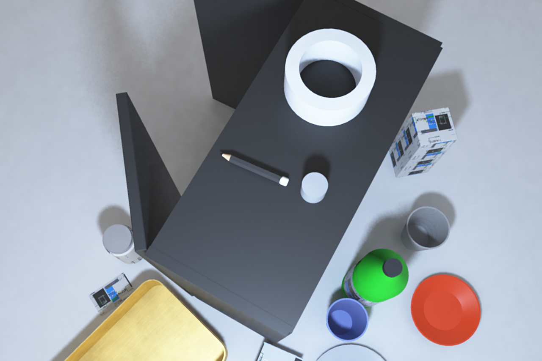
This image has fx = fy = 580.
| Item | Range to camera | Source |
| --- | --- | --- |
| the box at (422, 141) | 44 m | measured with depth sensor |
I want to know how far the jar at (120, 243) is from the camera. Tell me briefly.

Estimated at 44.5 inches.

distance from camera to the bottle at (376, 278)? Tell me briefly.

Maybe 38.8 inches.

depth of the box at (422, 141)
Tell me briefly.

Roughly 43.8 inches. The 44 m figure must have the wrong number or unit.

